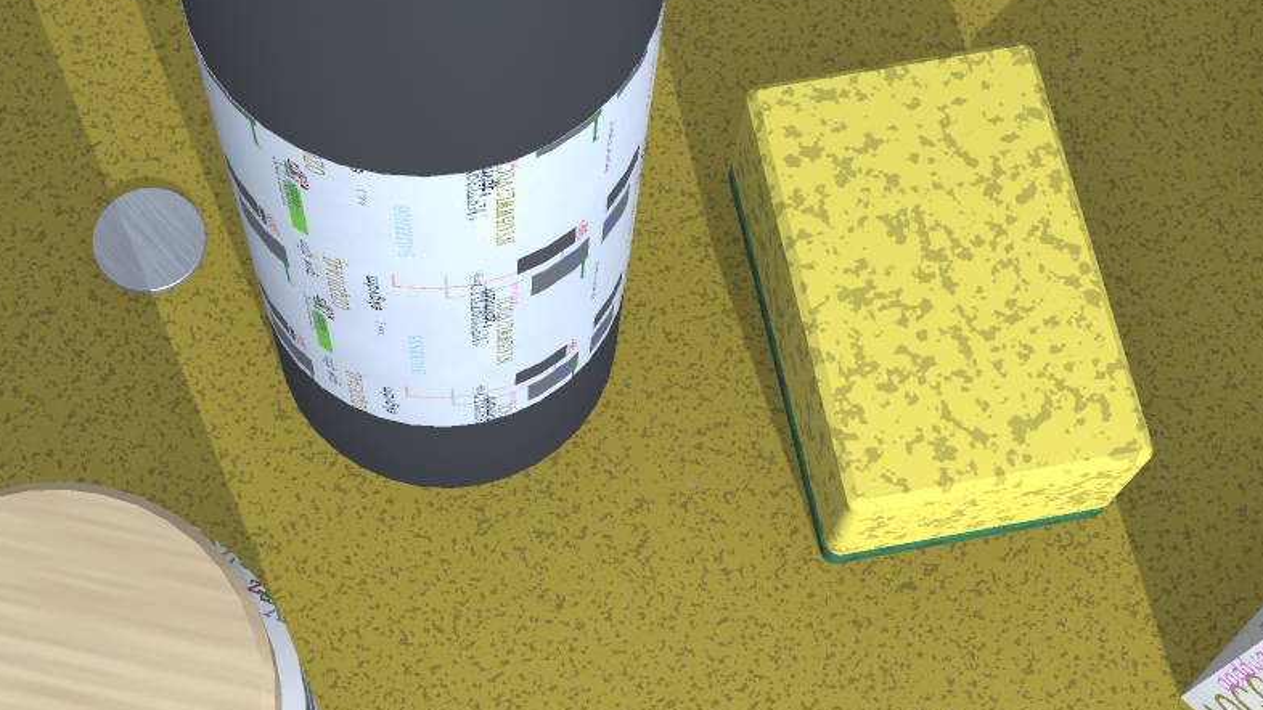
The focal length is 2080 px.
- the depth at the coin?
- 0.47 metres
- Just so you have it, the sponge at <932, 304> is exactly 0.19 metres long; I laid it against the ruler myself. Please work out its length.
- 0.19 metres
